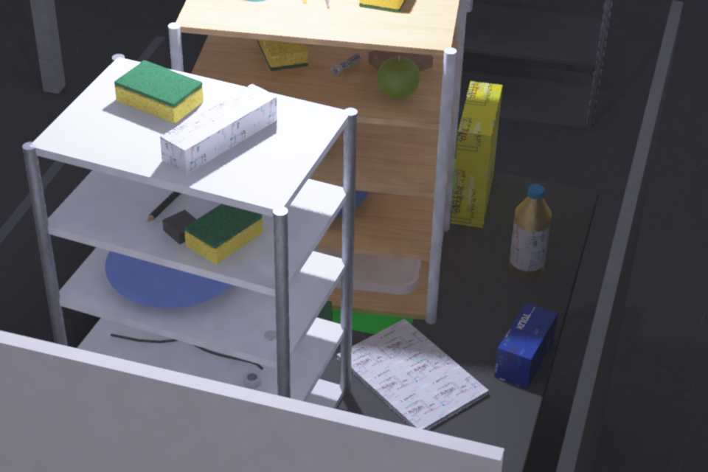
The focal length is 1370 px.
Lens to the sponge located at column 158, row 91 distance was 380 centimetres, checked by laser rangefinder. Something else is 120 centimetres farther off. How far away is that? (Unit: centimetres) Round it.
500 centimetres.
